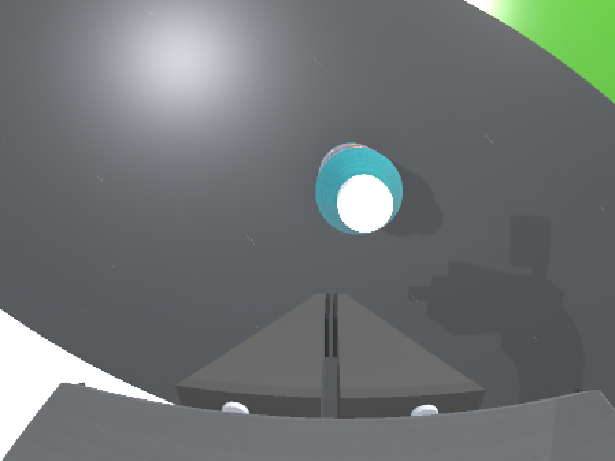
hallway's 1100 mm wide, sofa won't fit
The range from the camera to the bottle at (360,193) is 187 mm.
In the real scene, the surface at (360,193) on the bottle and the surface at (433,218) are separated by 156 mm, point to point.
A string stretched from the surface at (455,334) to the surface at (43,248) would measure 487 mm.
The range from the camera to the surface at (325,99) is 292 mm.
